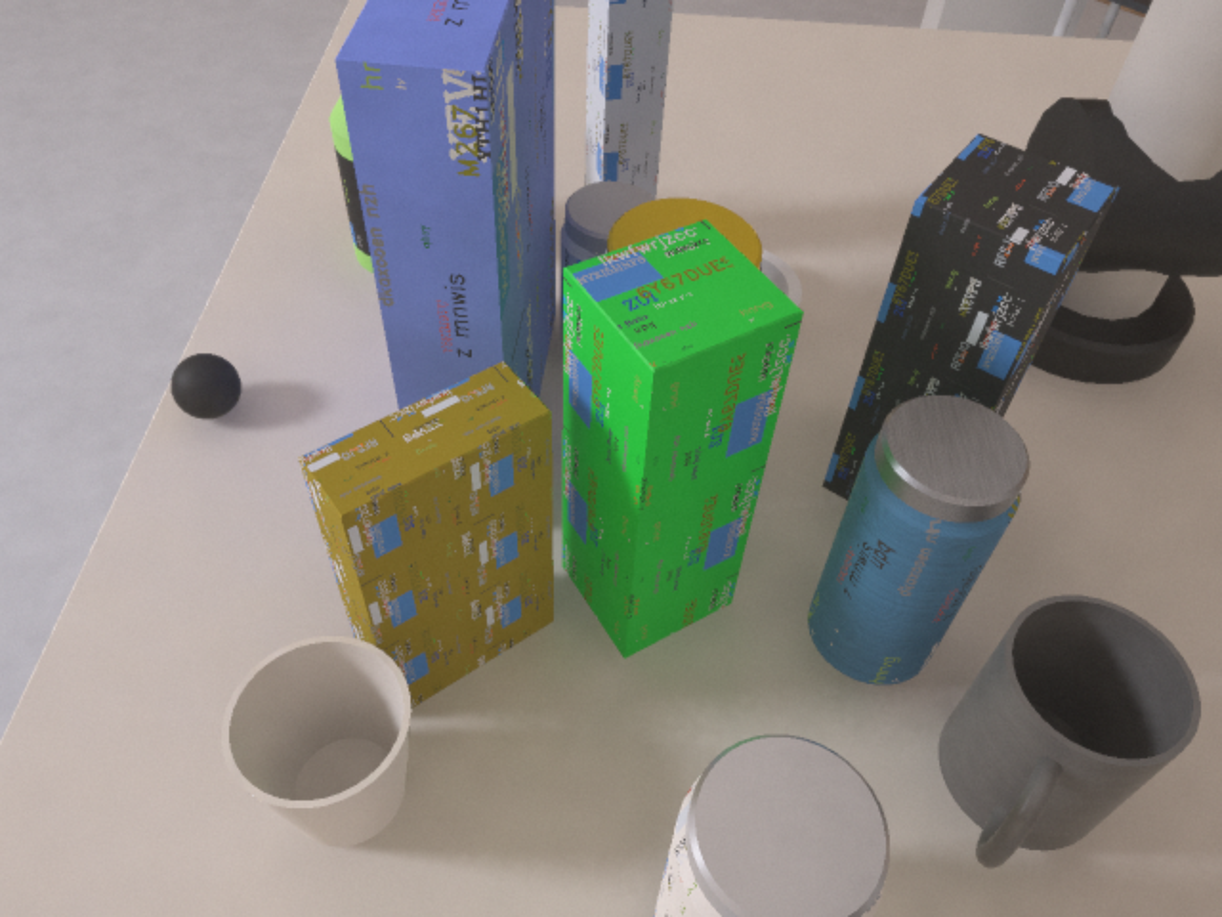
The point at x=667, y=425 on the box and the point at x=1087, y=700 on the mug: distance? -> I'd say 26.1 cm.
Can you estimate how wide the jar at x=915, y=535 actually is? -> It measures about 6.2 cm.
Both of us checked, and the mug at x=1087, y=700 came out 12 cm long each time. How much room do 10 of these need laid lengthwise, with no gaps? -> That comes to 120 cm.
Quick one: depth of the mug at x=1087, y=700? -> 47.4 cm from the camera.
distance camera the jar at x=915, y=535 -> 40.9 cm.
